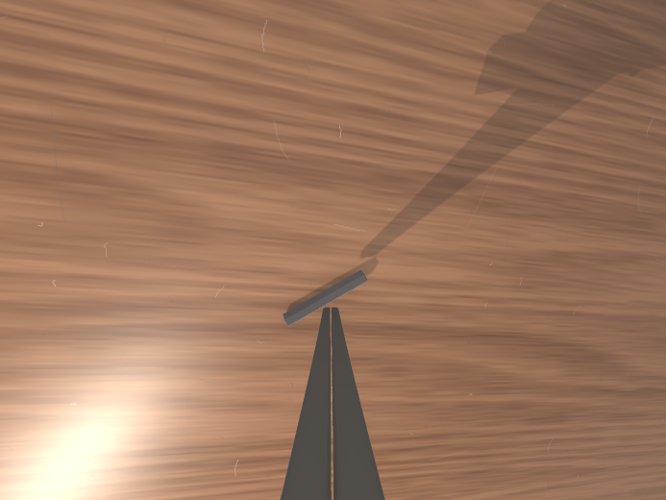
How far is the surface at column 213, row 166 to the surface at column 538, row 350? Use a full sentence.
From the surface at column 213, row 166 to the surface at column 538, row 350 it is 26.9 cm.

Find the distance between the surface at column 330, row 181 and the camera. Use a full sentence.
Along the camera's viewing axis, the surface at column 330, row 181 is 14.8 cm out.

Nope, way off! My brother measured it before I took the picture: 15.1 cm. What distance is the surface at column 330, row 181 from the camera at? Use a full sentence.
The camera sees the surface at column 330, row 181 at a depth of 15.1 cm.

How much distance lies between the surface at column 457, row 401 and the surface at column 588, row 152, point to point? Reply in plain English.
Straight-line distance, the surface at column 457, row 401 to the surface at column 588, row 152: 20.8 cm.

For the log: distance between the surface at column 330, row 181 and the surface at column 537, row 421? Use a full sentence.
Between the surface at column 330, row 181 and the surface at column 537, row 421, the distance is 27.3 cm.

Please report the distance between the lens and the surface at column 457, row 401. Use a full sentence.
The distance between the lens and the surface at column 457, row 401 is 20.1 cm.

